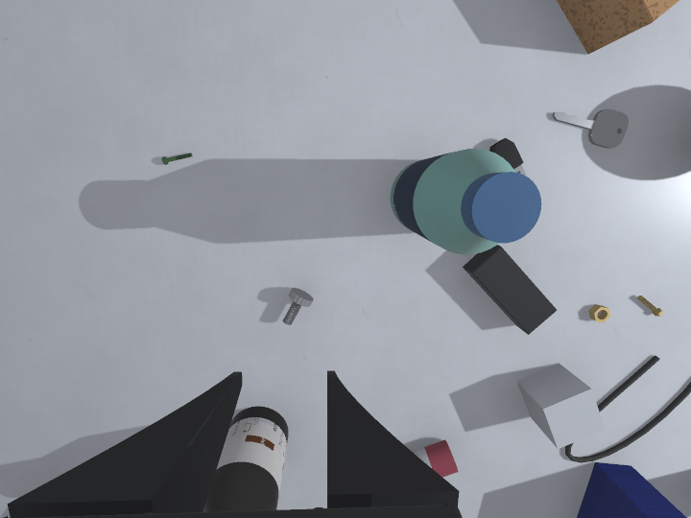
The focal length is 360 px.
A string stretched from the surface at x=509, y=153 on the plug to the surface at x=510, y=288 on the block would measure 10.1 centimeters.
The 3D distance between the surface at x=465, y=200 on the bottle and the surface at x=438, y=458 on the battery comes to 24.3 centimeters.
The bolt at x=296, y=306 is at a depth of 27.7 centimeters.
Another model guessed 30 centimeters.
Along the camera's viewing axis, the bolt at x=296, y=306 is 27.7 centimeters out.
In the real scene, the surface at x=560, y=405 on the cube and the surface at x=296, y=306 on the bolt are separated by 21.8 centimeters, point to point.
